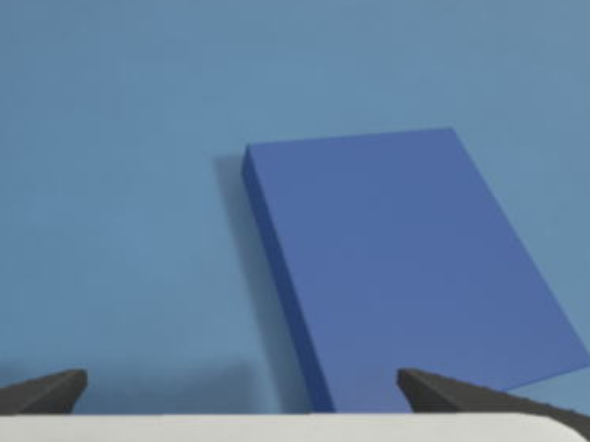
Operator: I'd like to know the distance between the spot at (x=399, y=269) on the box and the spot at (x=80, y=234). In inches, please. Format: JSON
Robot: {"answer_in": 6.2}
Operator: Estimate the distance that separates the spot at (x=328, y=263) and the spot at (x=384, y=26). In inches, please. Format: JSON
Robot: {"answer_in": 9.8}
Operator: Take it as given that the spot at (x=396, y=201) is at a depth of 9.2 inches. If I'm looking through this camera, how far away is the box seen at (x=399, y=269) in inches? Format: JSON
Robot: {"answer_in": 8.3}
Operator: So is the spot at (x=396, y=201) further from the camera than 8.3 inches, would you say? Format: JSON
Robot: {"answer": true}
